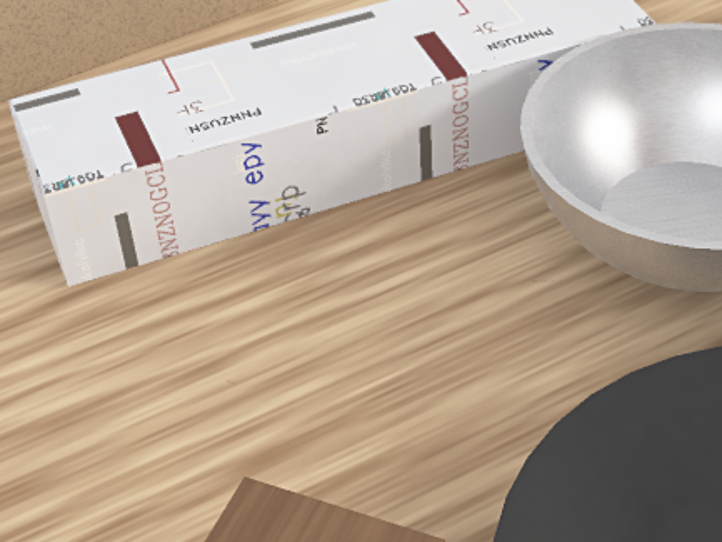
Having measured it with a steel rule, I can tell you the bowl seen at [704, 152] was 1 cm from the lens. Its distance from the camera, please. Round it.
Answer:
About 44 cm, going by the photo. Is 1 cm a typo?
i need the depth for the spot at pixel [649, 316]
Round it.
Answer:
Approximately 40 cm.
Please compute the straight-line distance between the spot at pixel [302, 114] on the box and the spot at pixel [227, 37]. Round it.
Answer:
Looks like 10 cm.
